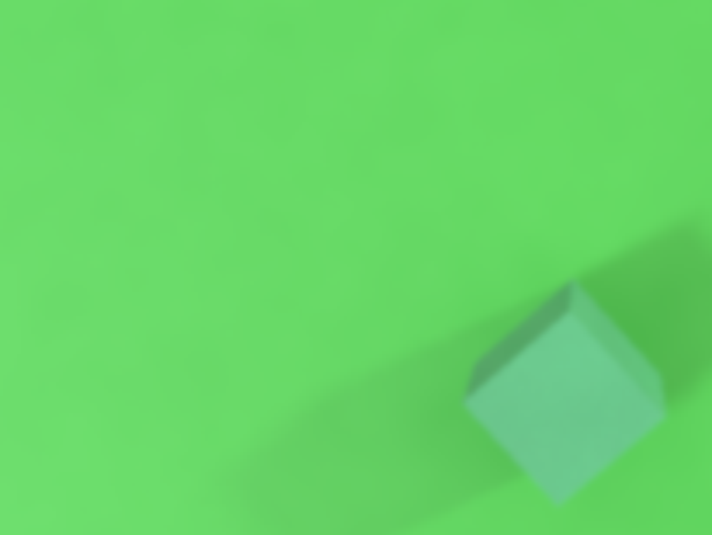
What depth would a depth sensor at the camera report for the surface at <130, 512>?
10.5 inches
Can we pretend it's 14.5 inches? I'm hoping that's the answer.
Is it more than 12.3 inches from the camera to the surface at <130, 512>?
nope
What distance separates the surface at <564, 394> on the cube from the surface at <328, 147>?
2.2 inches
